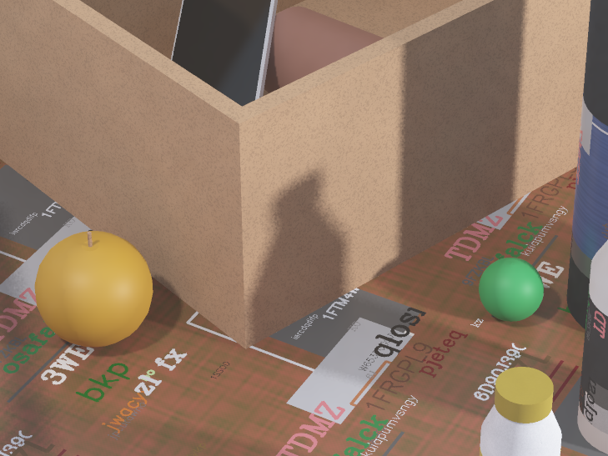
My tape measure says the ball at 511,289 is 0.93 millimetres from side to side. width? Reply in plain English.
That 0.93 millimetres doesn't fit this picture. I'd estimate 39 millimetres.
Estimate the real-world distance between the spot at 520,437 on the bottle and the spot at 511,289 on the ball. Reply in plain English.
It's about 200 millimetres.
